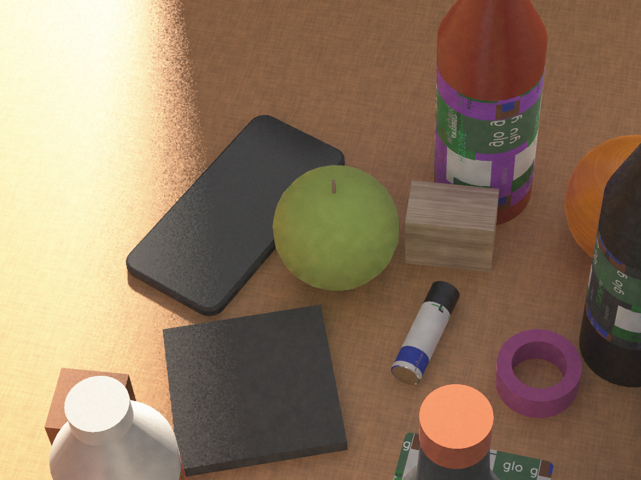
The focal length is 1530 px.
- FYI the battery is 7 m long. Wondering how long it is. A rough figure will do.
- That 7 m doesn't fit this picture. I'd estimate 7 cm.
